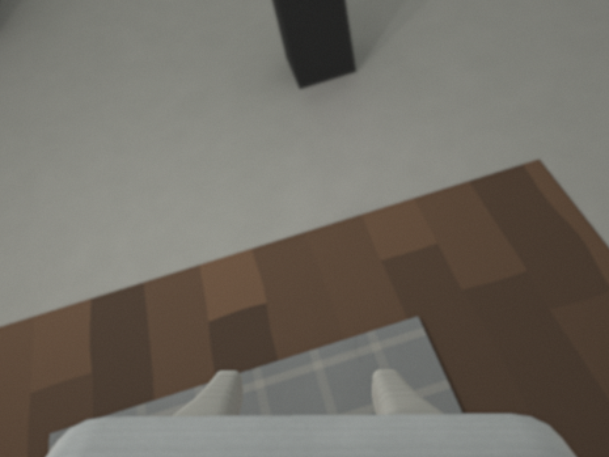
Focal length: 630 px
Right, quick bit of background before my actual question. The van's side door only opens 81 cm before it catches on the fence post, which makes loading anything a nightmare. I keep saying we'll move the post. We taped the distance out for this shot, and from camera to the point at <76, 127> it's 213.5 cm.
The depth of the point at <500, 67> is 191.7 cm.
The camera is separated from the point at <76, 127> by 213.5 cm.
